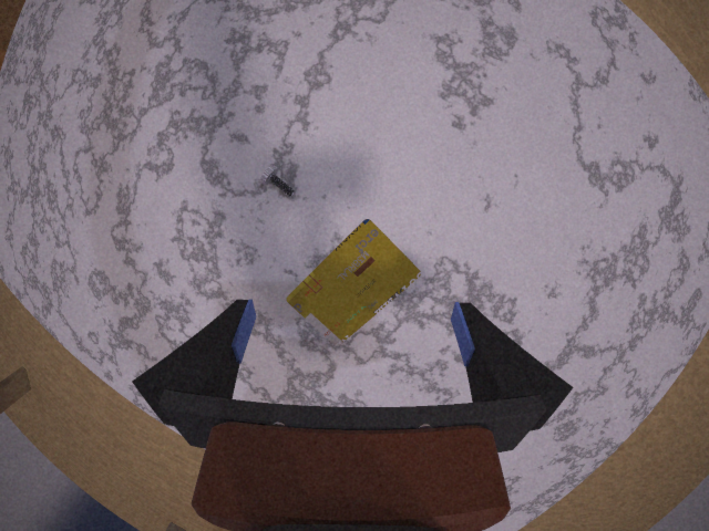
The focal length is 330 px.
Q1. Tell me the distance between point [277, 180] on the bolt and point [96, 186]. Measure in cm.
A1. Point [277, 180] on the bolt and point [96, 186] are 18.8 centimeters apart.

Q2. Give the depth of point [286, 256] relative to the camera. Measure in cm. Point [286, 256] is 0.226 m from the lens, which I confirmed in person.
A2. Seen from the camera, point [286, 256] lies at a depth of 22.6 centimeters.

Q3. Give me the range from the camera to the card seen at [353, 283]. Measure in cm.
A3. Seen from the camera, the card seen at [353, 283] lies at a depth of 22.6 centimeters.

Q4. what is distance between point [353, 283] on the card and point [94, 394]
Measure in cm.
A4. A straight line from point [353, 283] on the card to point [94, 394] would be 232.8 centimeters long.

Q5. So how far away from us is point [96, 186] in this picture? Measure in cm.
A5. Relative to the camera, point [96, 186] sits at a depth of 22.6 centimeters.

